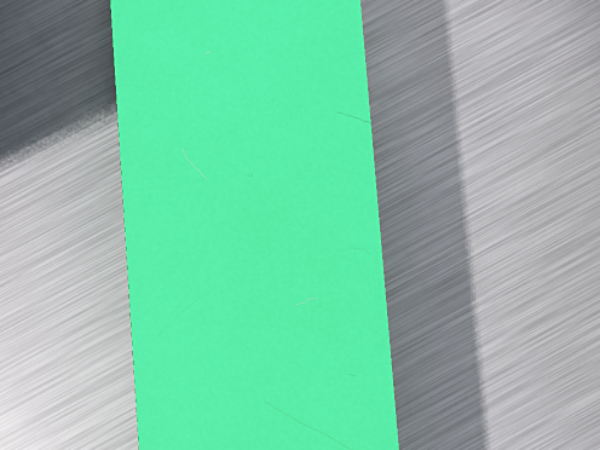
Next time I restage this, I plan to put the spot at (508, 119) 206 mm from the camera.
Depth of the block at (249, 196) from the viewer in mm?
372 mm
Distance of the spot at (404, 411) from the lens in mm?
428 mm
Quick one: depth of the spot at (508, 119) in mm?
439 mm
